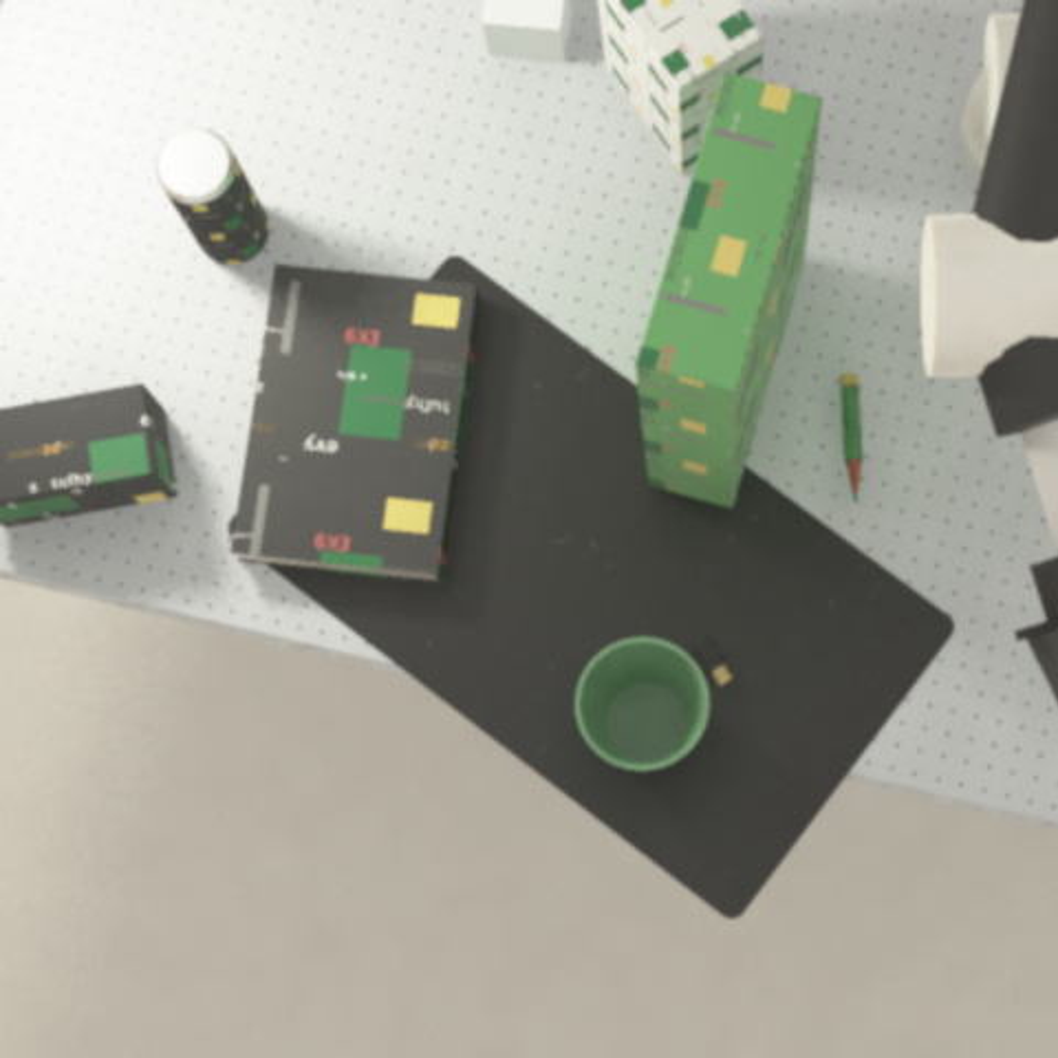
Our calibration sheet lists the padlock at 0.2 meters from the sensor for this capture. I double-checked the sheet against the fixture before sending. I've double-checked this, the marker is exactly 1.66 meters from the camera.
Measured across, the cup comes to 0.09 meters.
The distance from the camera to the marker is 1.66 meters.
